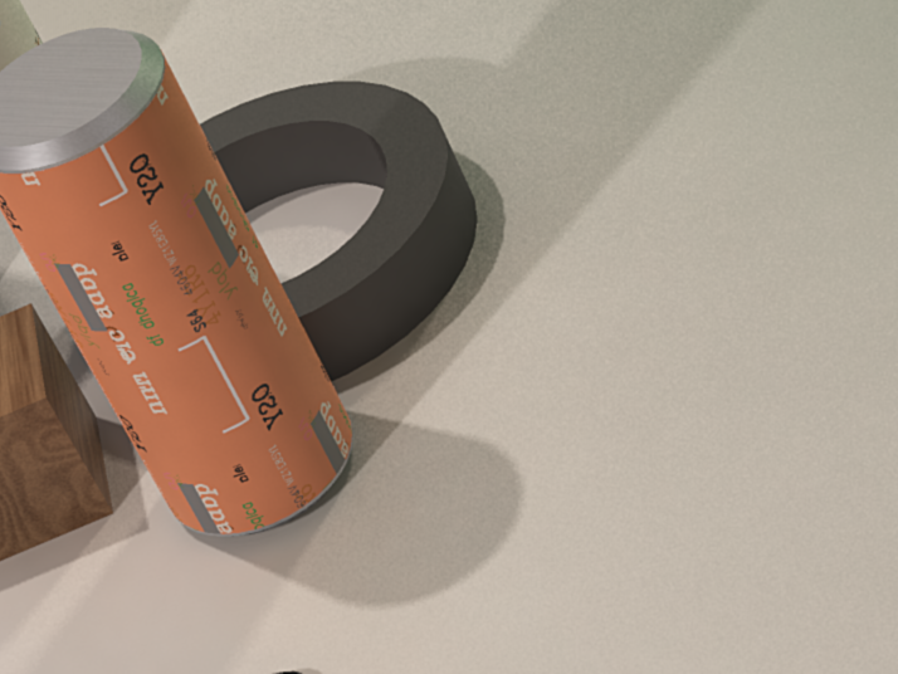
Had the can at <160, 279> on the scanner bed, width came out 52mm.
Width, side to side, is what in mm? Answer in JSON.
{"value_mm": 52}
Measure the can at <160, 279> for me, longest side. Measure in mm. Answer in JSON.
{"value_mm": 140}
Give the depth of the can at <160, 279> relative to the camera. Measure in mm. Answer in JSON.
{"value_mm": 744}
